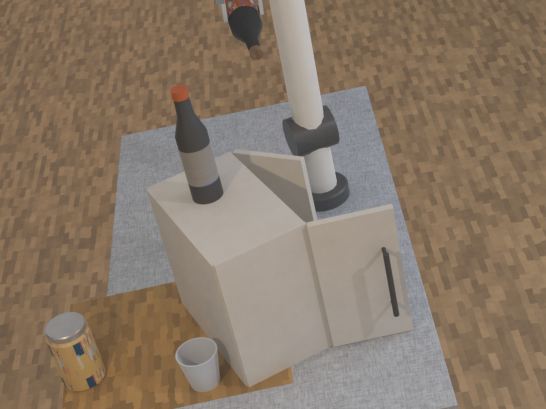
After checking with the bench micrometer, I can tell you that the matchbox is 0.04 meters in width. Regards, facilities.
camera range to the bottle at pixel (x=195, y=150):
2.03 meters.
